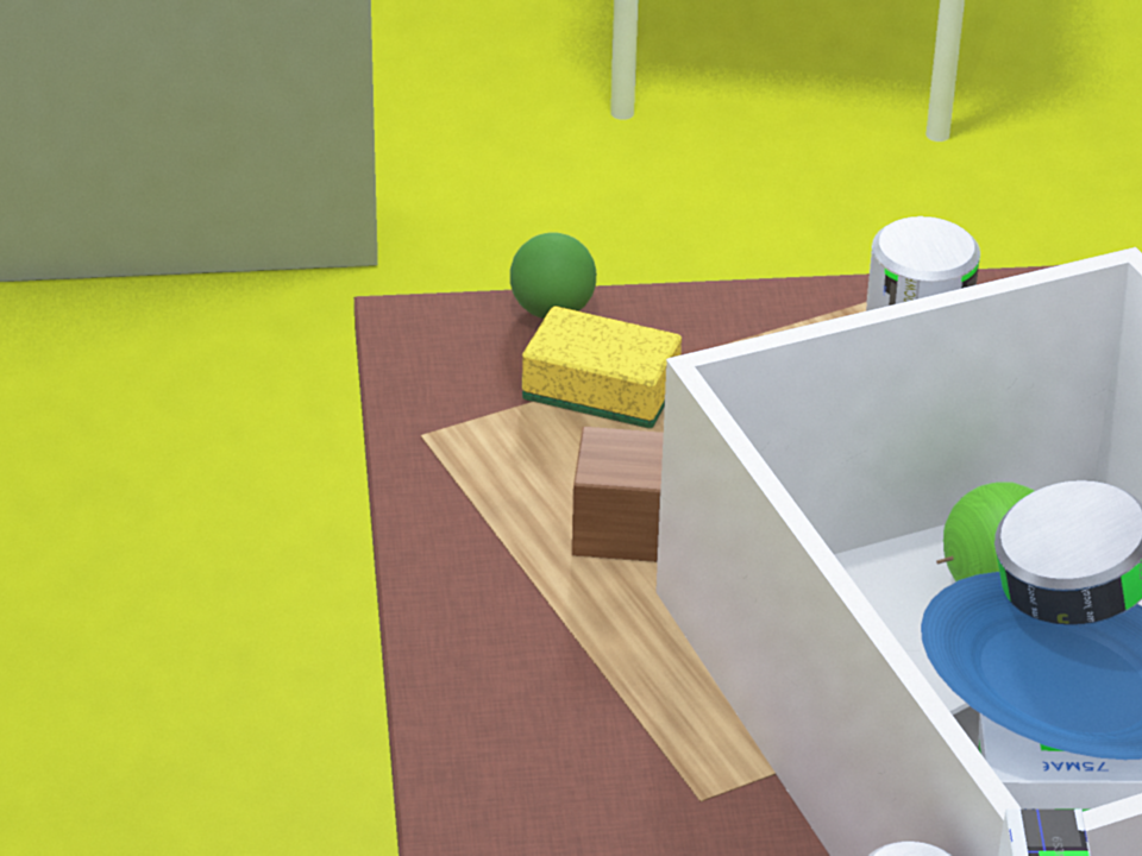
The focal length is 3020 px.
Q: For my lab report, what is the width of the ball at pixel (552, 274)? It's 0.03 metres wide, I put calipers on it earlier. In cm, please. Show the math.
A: Real size: about 3.0 cm (given)
Answer: 3.0 cm
